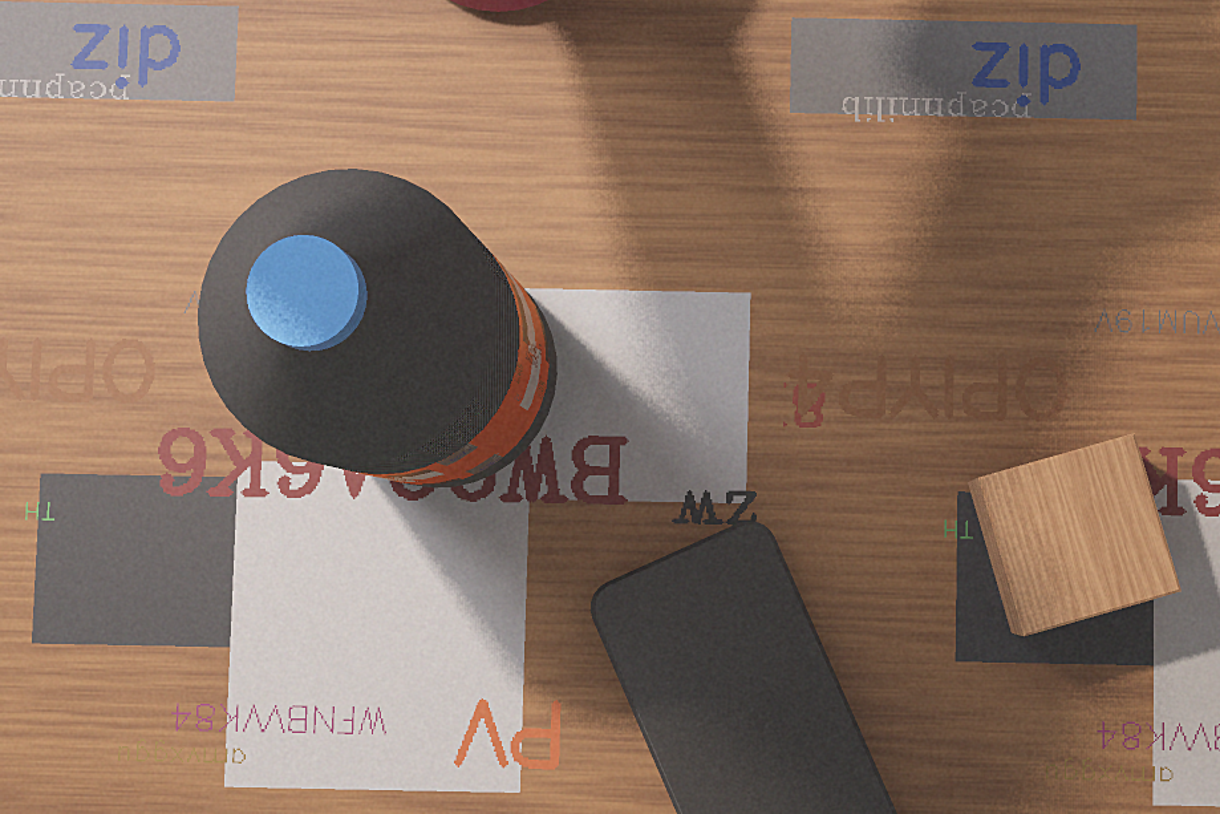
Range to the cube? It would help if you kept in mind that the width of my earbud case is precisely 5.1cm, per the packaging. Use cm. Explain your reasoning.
Real size ≈ 6.2 cm
Edges: (990, 560), (1157, 512)
Size in pixels = sqrt((1157 - 990)^2 + (560 - 512)^2) = 174 px
Focal length ≈ 2850 px
Depth = focal length * real size / size in pixels = 2850 * 6.2 / 174 = 101.6 cm
